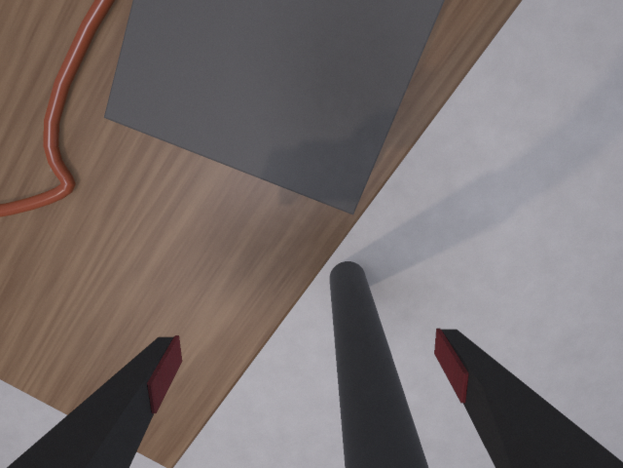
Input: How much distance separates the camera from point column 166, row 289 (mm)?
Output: 237
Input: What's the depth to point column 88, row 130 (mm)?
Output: 214
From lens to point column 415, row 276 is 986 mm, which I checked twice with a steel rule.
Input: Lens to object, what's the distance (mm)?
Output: 986
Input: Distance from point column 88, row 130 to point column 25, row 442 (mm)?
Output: 1296
